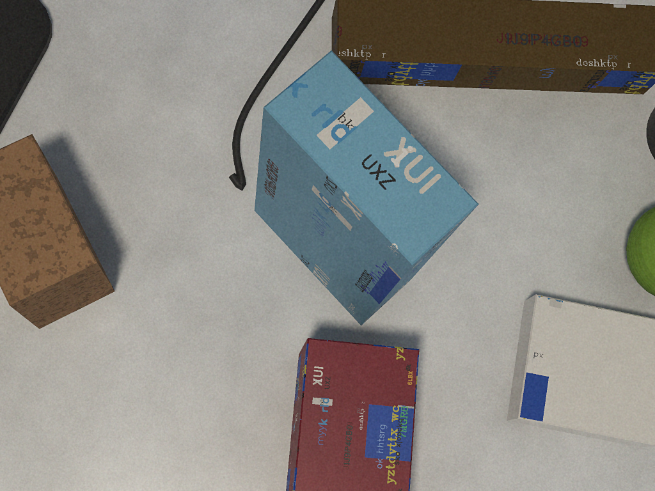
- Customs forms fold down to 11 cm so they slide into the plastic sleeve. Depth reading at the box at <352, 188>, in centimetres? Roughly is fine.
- ~44 cm
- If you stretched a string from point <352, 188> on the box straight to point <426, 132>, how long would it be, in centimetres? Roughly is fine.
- ~21 cm
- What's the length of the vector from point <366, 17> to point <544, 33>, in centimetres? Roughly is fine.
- ~11 cm
